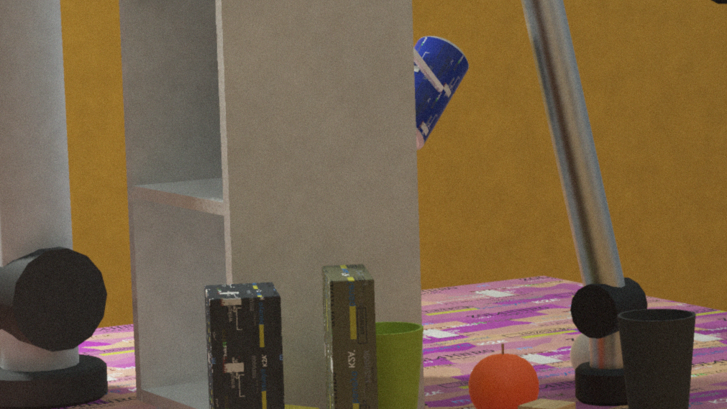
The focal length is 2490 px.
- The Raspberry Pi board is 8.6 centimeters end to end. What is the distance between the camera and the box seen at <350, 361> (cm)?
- 219 cm
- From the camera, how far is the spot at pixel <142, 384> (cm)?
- 255 cm
